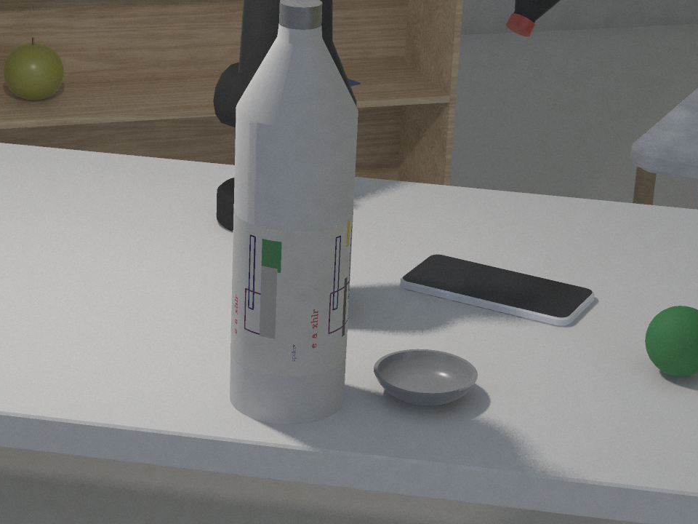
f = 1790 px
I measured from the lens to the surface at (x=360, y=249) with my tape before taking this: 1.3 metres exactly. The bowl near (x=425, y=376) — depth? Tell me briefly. 1.1 metres from the camera.
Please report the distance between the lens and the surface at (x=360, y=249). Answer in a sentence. I'll go with the given 1.3 metres.
